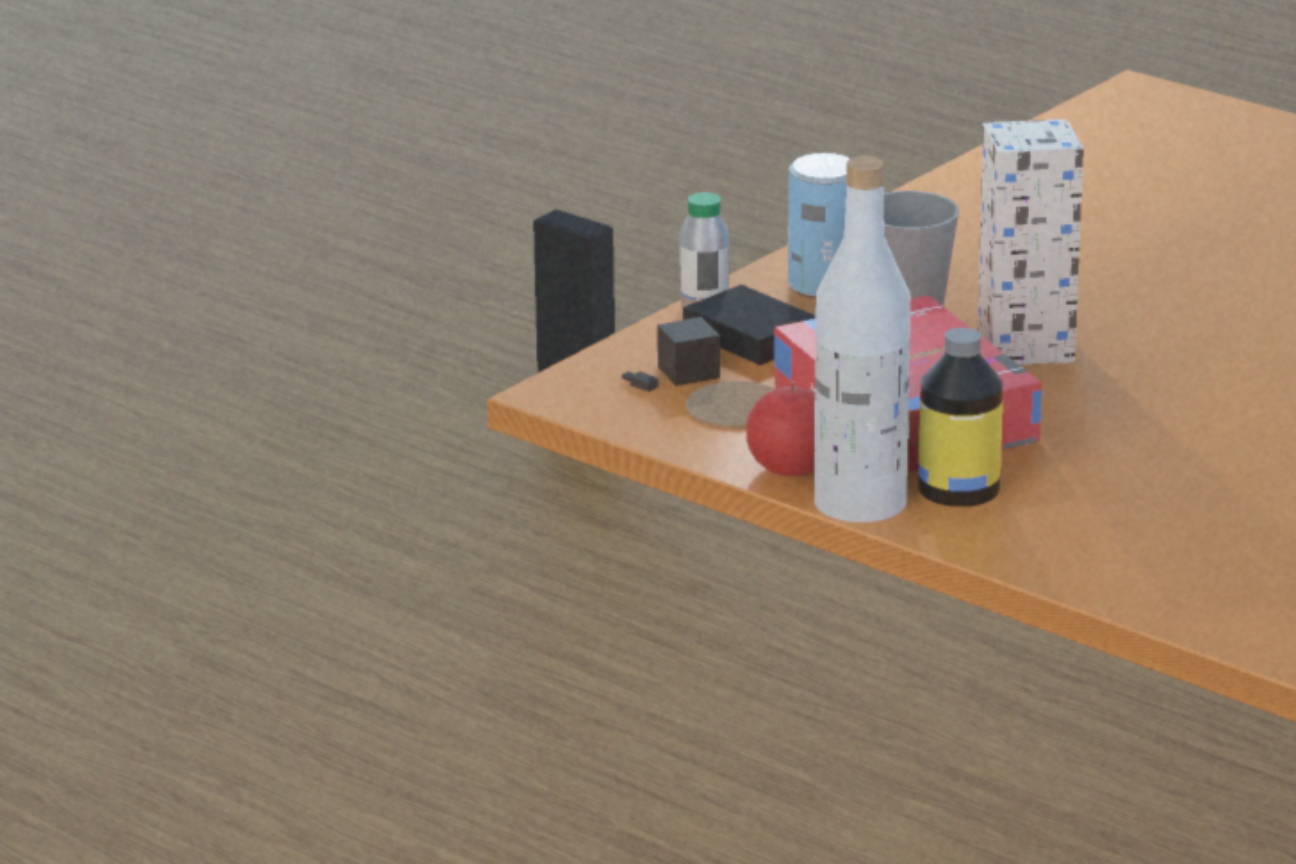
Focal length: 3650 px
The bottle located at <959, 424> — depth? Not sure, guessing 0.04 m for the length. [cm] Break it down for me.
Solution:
True size ≈ 15.0 cm
Endpoints: (958, 506), (963, 328)
Size in the image = √((963 − 958)² + (506 − 328)²) = 178 px
Depth = focal length × true size / size in the image = 3650 × 15.0 / 178 = 307.6 cm
